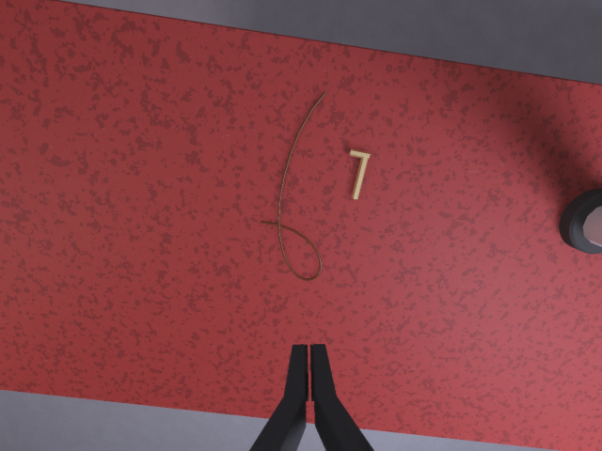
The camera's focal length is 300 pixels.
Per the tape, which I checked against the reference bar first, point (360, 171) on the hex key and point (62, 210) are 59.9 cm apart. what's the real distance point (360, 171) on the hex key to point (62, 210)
It's 59.9 cm.

